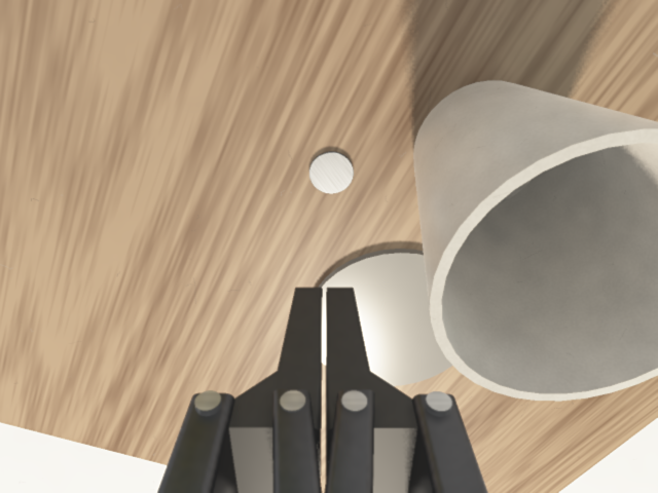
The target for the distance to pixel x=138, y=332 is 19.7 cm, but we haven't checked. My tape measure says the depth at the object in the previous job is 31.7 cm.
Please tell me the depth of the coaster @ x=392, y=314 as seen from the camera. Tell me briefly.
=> Measured from the camera, the coaster @ x=392, y=314 is 24.5 cm away.
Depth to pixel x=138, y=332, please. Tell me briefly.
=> In camera coordinates, pixel x=138, y=332 has a depth of 25.4 cm.
